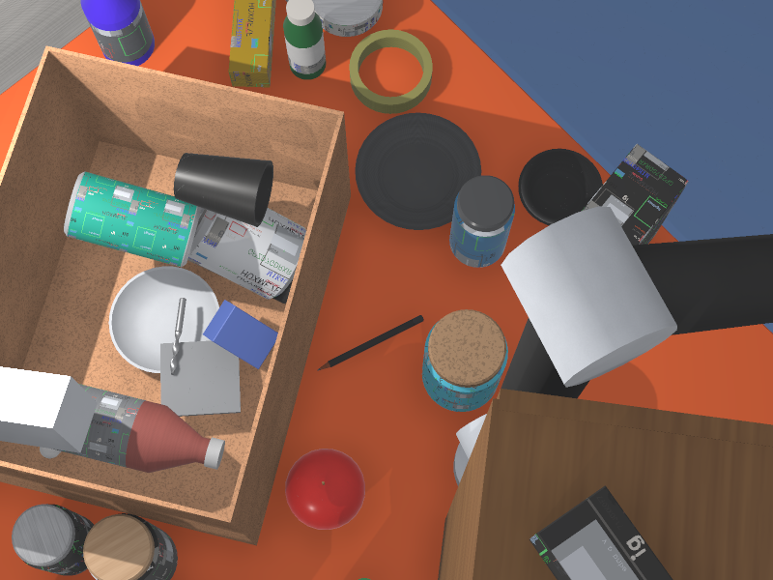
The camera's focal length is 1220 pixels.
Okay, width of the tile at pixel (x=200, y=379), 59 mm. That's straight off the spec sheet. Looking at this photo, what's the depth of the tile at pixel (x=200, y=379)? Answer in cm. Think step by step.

True size ≈ 5.9 cm (as stated)
Edge pixels: (161, 379), (239, 377)
Size in pixels = √((239 − 161)² + (379 − 377)²) = 78 px
Depth = focal length × true size / size in pixels = 1220 × 5.9 / 78 = 92.3 cm
